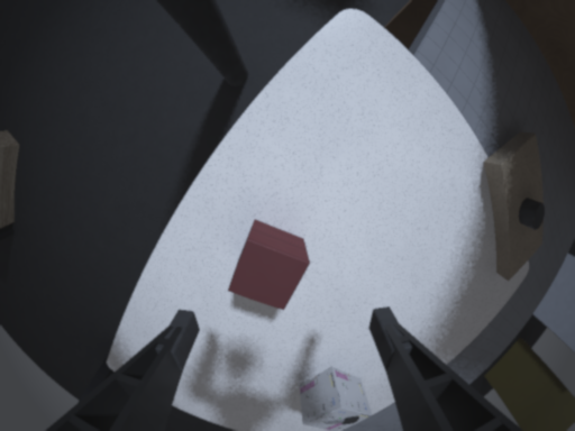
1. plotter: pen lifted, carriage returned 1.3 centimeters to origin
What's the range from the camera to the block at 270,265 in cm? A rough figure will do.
Roughly 14 centimeters from the viewpoint.
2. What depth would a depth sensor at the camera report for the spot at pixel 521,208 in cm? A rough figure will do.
Estimated at 15 centimeters.
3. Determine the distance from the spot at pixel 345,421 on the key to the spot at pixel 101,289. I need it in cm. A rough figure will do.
About 148 centimeters apart.
